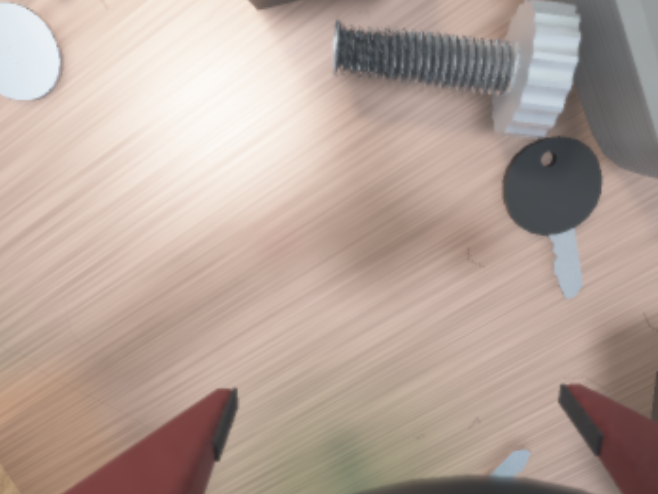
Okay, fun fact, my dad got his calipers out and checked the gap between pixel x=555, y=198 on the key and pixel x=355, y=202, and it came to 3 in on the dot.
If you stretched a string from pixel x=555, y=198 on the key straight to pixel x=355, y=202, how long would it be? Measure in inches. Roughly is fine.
3 in
